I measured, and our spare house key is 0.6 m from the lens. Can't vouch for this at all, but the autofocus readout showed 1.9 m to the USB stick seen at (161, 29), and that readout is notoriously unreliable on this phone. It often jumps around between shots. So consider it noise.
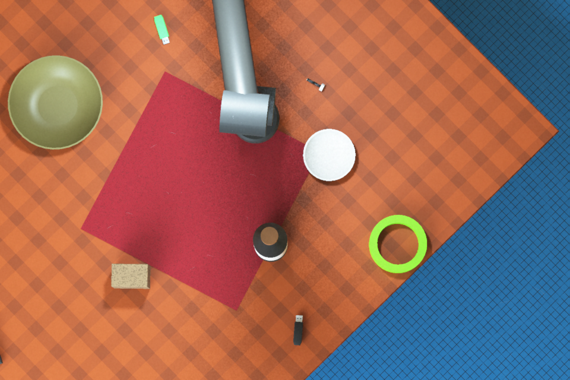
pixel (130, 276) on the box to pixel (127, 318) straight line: 0.1 m
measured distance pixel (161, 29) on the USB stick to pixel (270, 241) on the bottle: 0.5 m
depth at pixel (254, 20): 3.7 m
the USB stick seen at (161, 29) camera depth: 3.7 m
